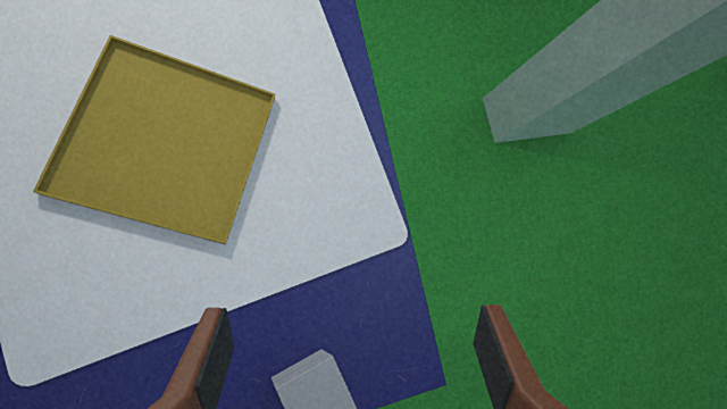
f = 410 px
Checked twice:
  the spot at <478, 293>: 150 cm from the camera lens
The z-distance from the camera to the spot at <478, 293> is 150 cm.
